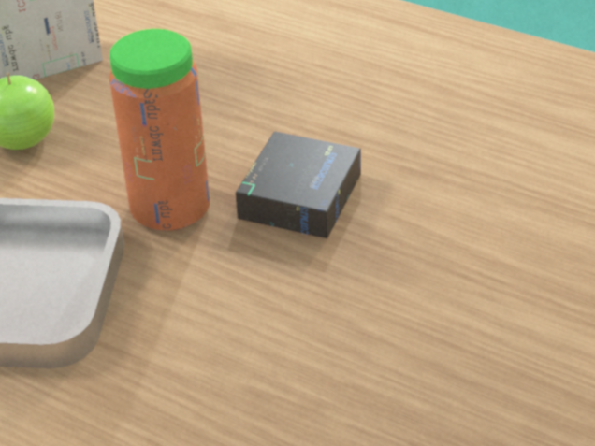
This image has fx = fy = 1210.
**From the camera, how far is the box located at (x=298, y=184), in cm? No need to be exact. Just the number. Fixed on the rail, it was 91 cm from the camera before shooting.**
91

